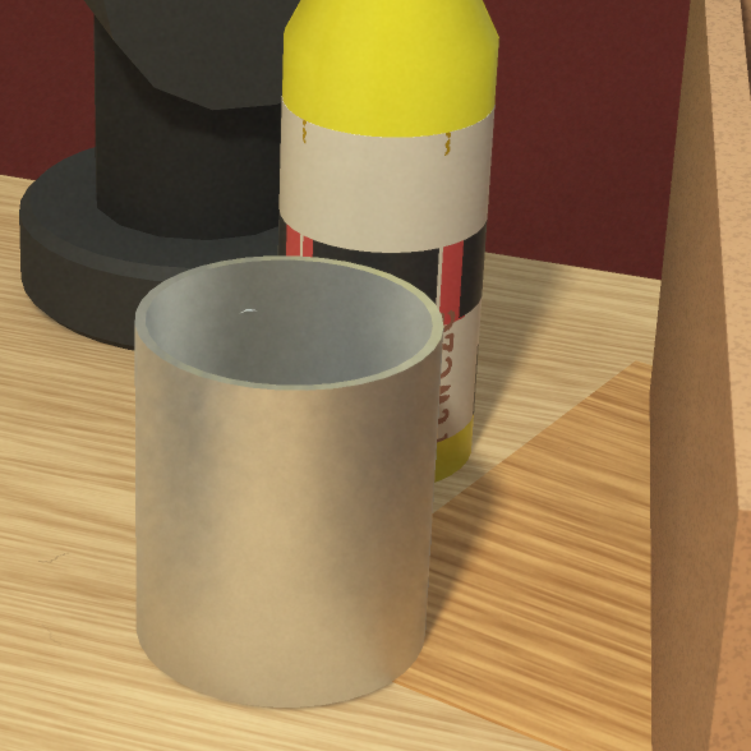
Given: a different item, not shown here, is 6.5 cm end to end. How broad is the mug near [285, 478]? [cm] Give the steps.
Distance ≈ 71.5 cm
Opposite edges: (136, 481), (433, 481)
Span in pixels = 433 - 136 = 297 px
Focal length ≈ 2550 px
Actual span = distance × span in pixels / focal length = 71.5 × 297 / 2550 = 8.3 cm
